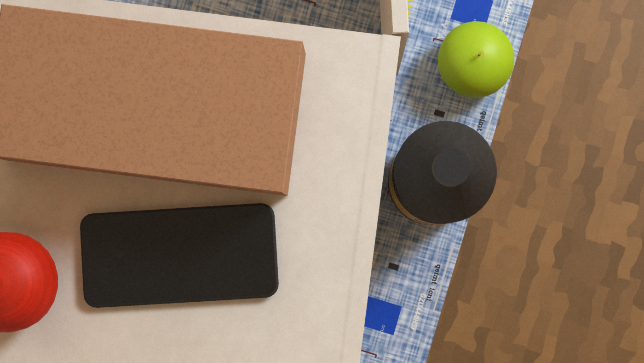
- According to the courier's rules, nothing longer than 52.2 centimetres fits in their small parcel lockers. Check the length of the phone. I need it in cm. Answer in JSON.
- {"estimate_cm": 15.6}
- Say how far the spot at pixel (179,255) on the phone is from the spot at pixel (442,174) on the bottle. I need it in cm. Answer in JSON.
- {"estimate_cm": 22.1}
